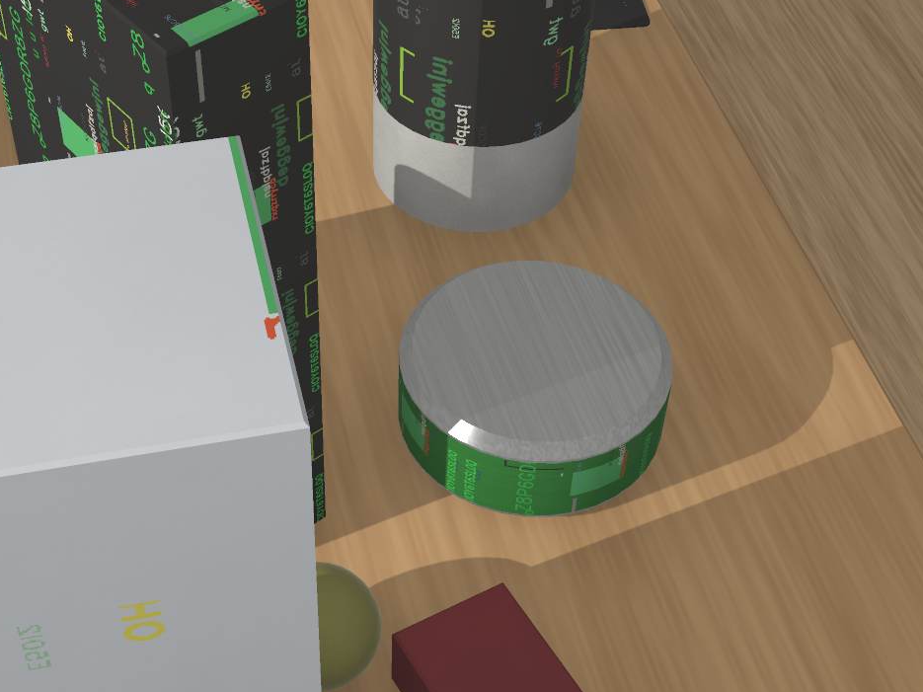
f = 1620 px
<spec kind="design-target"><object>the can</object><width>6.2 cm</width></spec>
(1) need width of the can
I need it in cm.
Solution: 8.2 cm
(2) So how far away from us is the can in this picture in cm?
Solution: 49.1 cm
